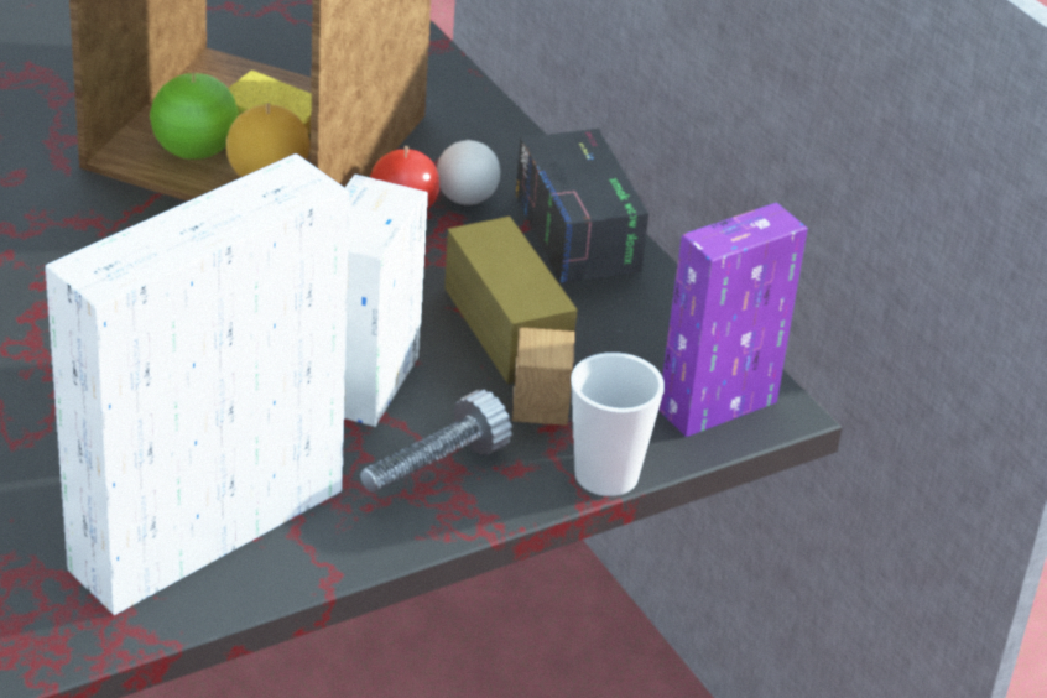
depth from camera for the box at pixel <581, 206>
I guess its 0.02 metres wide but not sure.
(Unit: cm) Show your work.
True size ≈ 9.1 cm
Edge pixels: (534, 229), (627, 180)
Size in the image = sqrt((627 - 534)^2 + (229 - 180)^2) = 105 px
Focal length ≈ 2330 px
Distance from the camera = focal length * true size / size in the image = 2330 * 9.1 / 105 = 201.9 cm
